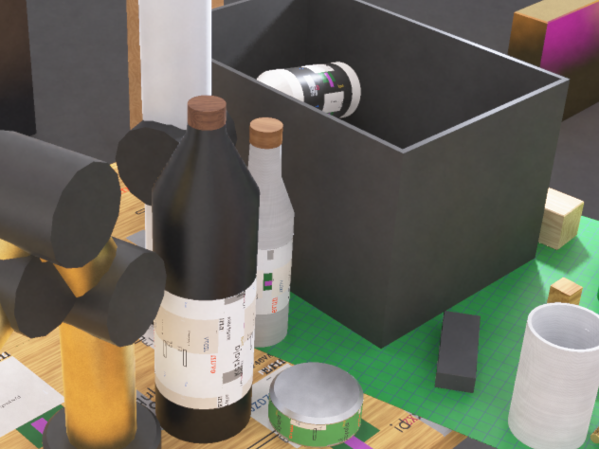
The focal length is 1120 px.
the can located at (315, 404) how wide 8.2 cm
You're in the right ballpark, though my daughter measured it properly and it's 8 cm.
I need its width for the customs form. 8 cm
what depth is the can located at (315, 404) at 96 cm
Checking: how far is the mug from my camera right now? 92.5 cm
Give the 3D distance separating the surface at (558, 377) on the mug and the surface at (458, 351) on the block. 14.2 cm
